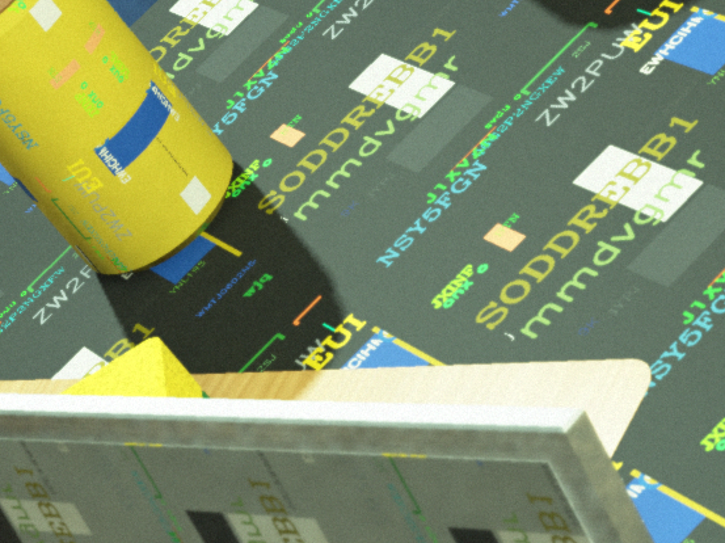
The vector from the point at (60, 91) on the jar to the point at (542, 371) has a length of 25 cm.
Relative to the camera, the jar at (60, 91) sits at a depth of 122 cm.
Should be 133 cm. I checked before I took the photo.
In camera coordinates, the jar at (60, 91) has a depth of 133 cm.
